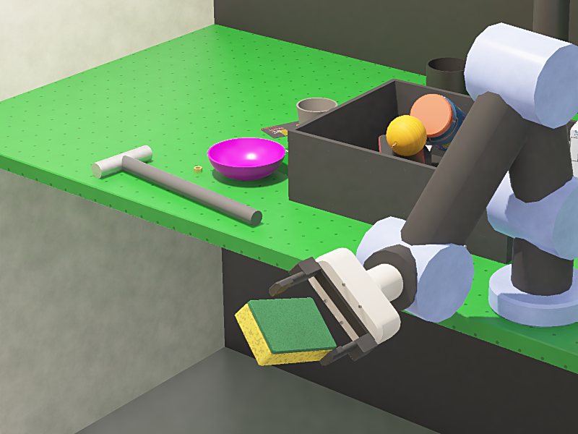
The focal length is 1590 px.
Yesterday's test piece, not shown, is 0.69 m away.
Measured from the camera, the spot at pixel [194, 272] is 3.57 m away.
